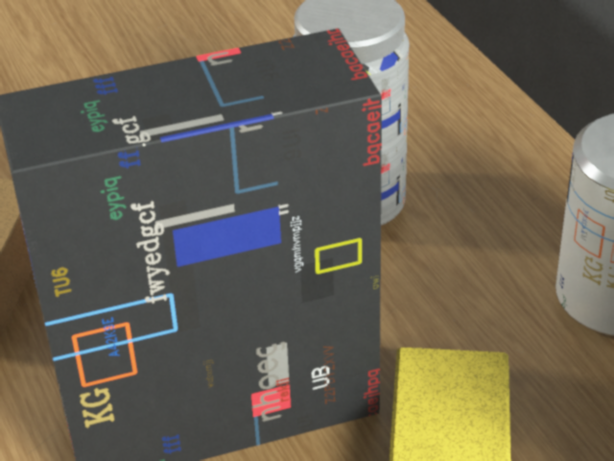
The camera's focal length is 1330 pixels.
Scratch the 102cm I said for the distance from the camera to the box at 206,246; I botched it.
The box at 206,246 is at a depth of 60cm.
